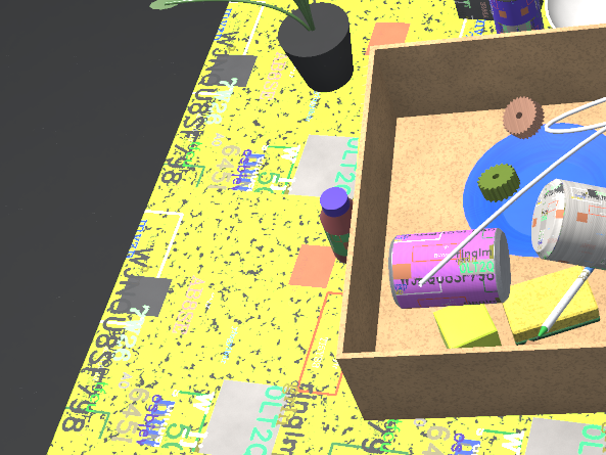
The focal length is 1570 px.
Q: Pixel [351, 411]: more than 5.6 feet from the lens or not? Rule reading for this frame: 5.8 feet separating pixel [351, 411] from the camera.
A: yep
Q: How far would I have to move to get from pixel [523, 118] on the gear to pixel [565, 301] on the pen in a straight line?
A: 0.9 feet
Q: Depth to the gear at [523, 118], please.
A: 6.1 feet
